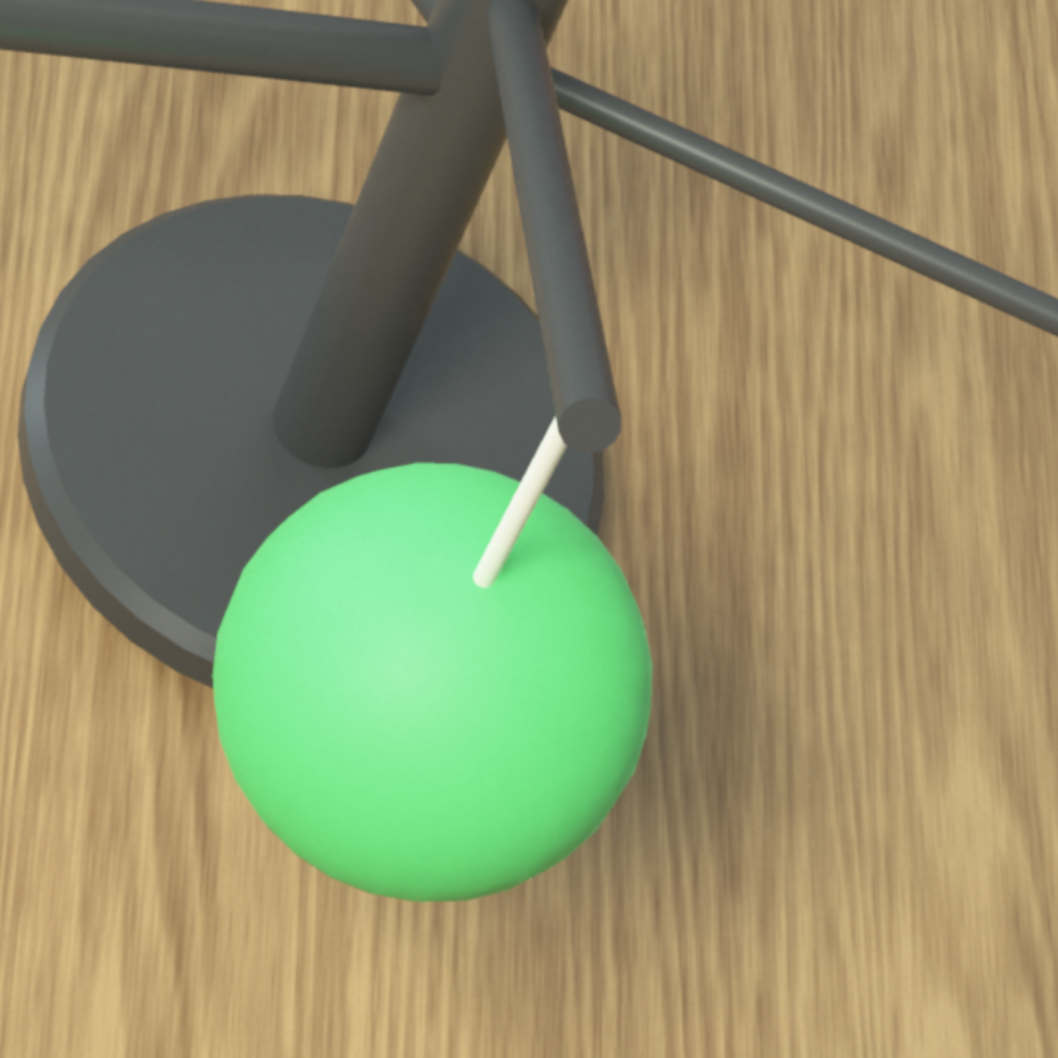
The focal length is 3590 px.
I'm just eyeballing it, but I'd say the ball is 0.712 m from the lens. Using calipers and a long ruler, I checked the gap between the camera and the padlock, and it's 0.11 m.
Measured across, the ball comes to 0.061 m.
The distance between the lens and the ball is 0.482 m.
